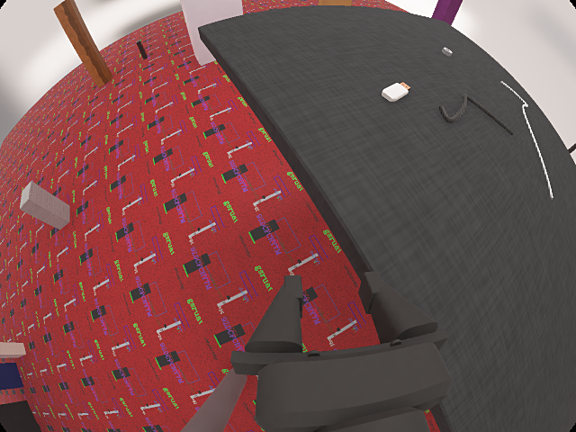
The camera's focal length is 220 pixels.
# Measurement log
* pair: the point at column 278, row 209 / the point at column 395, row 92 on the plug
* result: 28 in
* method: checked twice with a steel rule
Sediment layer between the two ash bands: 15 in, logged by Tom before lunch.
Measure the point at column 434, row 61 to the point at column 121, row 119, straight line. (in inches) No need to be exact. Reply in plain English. Straight line: 63 in.
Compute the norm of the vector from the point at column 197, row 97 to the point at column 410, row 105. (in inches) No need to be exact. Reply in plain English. 50 in
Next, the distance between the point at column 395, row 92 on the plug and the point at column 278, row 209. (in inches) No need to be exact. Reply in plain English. It comes to 28 in.
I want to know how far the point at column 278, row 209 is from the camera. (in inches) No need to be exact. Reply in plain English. 33 in.
